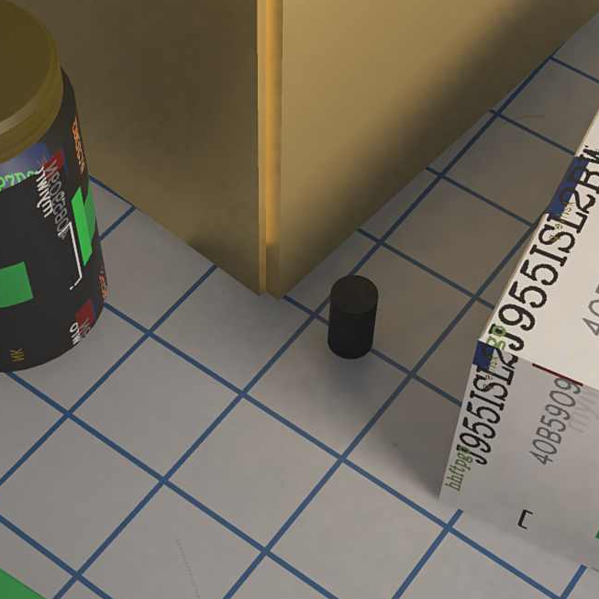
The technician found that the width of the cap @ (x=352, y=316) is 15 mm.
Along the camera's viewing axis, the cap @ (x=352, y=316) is 406 mm out.
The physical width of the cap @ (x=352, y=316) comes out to 15 mm.
